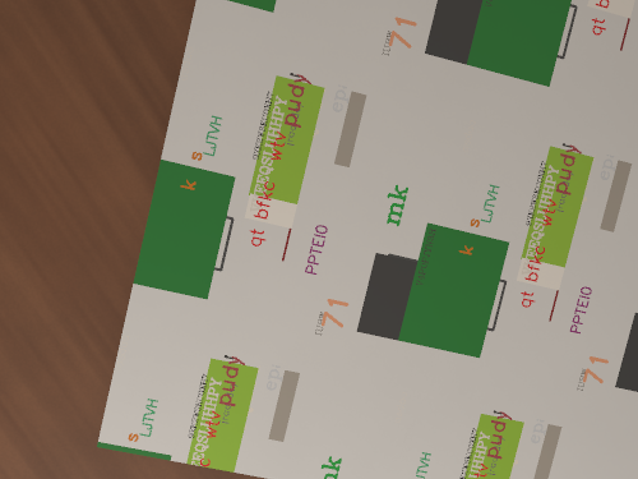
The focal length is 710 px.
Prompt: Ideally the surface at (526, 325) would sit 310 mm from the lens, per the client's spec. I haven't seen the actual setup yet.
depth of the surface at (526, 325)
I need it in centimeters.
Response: 24.6 cm

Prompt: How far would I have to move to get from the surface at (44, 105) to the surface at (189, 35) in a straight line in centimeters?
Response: 5.1 cm

